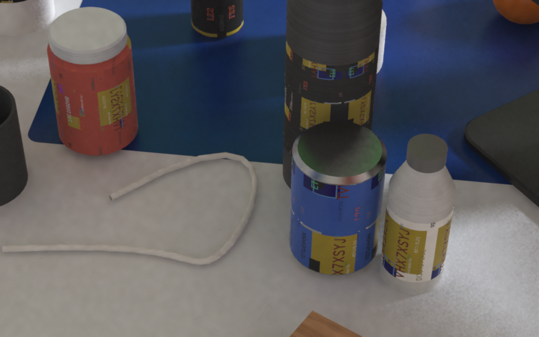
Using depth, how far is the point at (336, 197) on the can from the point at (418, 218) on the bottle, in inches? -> 2.5 inches
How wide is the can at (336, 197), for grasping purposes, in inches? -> 2.8 inches
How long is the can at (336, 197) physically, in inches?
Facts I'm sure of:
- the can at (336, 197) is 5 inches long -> 5 inches
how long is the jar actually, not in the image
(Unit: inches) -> 5.2 inches
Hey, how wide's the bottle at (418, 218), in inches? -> 2 inches
